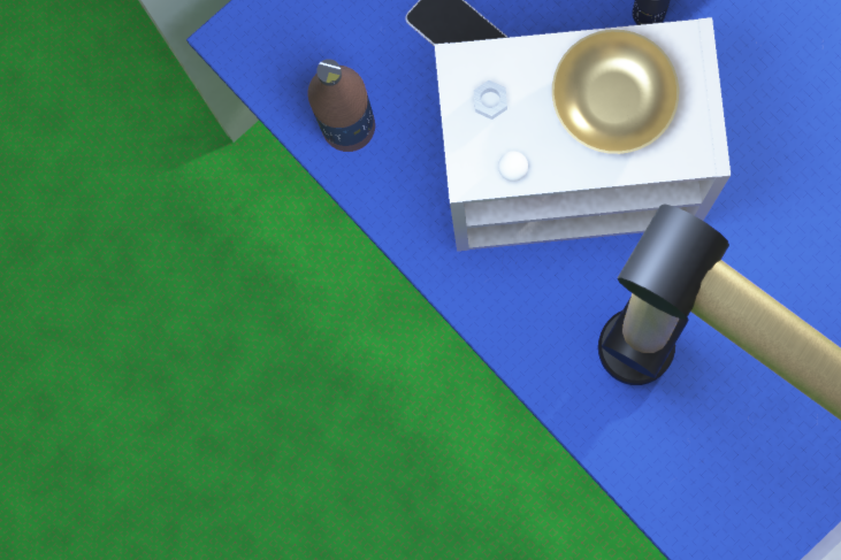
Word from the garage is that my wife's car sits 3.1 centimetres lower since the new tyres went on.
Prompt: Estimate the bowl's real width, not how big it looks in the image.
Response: Somewhere near 15 centimetres.

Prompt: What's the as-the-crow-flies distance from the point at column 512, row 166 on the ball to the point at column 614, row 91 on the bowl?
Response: ~16 centimetres

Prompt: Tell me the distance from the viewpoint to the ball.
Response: It's roughly 221 centimetres from the lens.

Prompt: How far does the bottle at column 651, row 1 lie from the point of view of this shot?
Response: Maybe 254 centimetres.

